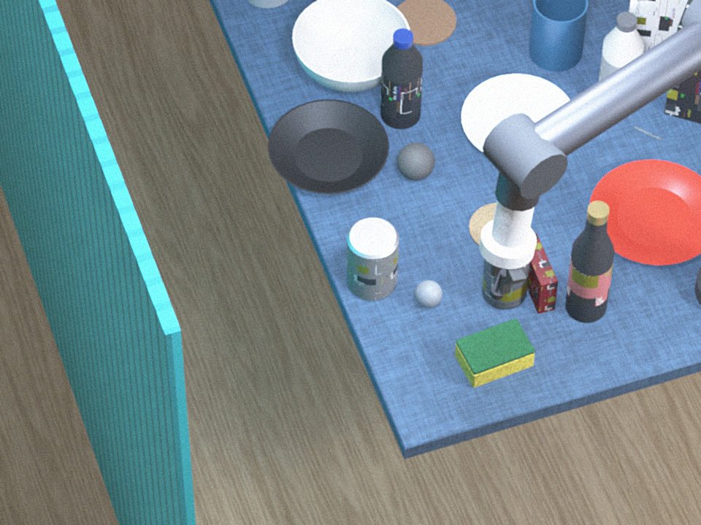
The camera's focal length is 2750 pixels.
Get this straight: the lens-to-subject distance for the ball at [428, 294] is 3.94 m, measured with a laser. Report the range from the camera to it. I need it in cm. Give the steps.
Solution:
Distance = 394.0 cm (given)
So the depth is 394.0 cm.
